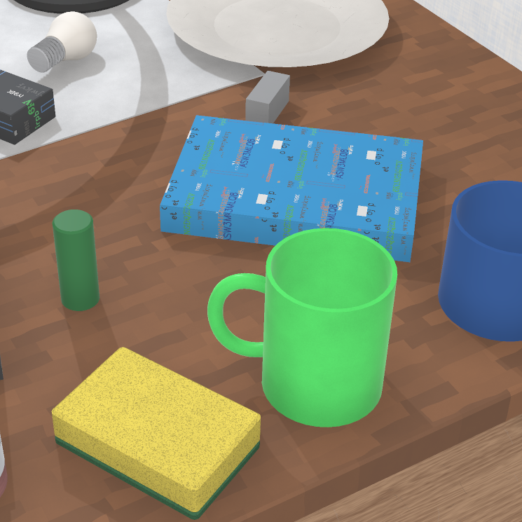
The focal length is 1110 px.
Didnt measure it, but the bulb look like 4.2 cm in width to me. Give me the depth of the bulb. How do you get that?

Actual size ≈ 3.6 cm
Edge pixels: (49, 31), (77, 60)
Size in pixels = √((77 - 49)² + (60 - 31)²) = 40 px
Distance from the camera = focal length · actual size / size in pixels = 1110 · 3.6 / 40 = 99.9 cm
